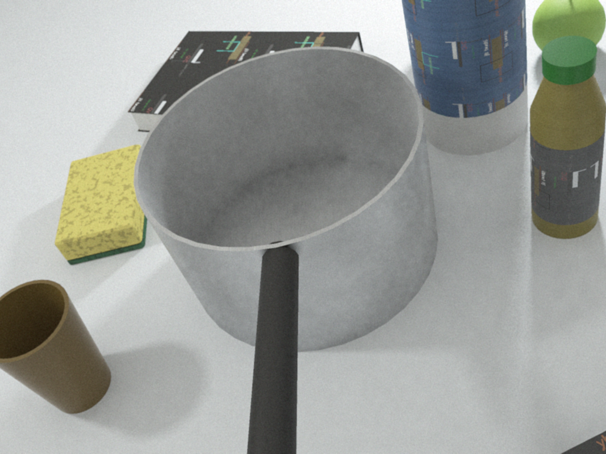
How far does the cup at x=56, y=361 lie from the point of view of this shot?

461 millimeters.

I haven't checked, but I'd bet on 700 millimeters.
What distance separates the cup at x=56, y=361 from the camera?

461 millimeters.

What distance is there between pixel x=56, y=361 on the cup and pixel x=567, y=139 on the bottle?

350 millimeters.

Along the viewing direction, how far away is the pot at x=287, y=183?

615 millimeters.

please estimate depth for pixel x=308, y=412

469 millimeters.

